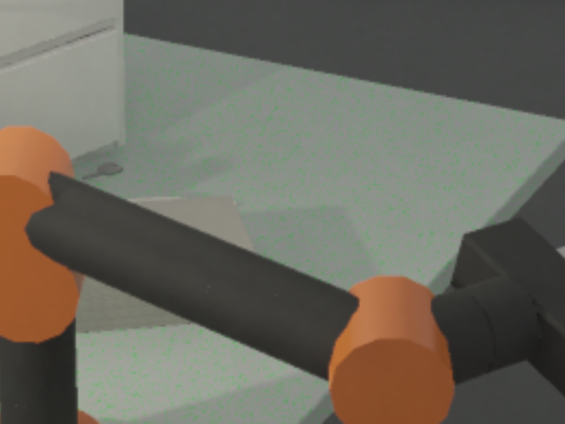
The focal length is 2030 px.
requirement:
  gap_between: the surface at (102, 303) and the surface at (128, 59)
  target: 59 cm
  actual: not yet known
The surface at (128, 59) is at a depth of 265 cm.
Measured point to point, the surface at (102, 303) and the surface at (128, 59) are 73 cm apart.
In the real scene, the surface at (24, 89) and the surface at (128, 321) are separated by 36 cm, point to point.
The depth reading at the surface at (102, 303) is 198 cm.
